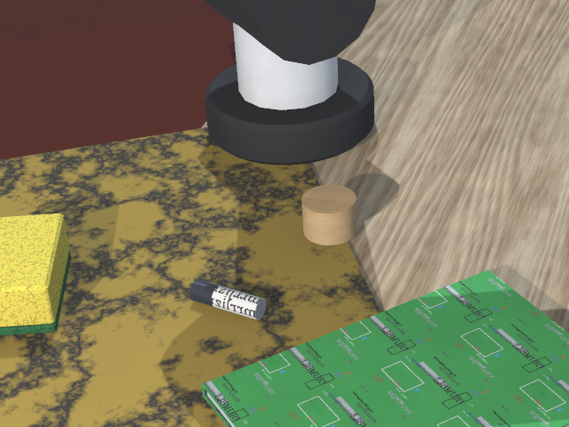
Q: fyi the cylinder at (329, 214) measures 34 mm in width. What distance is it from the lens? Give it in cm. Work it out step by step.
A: Physical size ≈ 3.4 cm (from the question)
Opposite edges: (302, 215), (356, 213)
Apparent size = √((356 - 302)² + (215 - 213)²) = 54 px
Focal length ≈ 1260 px
Distance from the camera = focal length × physical size / apparent size = 1260 × 3.4 / 54 = 79.3 cm
